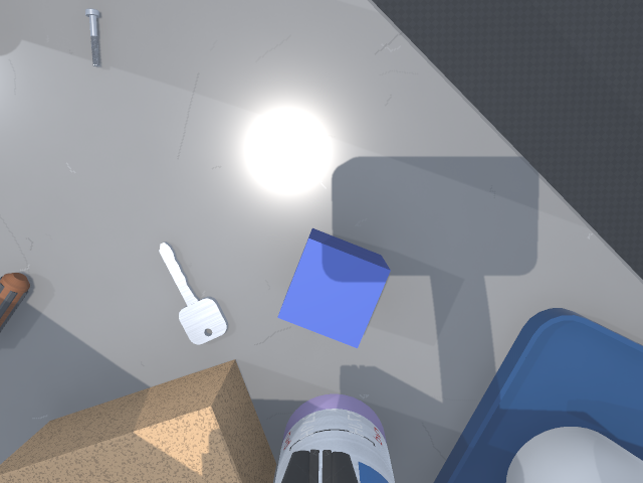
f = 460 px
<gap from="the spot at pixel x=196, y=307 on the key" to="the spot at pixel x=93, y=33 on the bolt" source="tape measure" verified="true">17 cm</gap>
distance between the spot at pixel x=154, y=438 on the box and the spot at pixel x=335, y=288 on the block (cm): 12.1
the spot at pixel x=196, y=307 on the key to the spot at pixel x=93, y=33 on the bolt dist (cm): 17
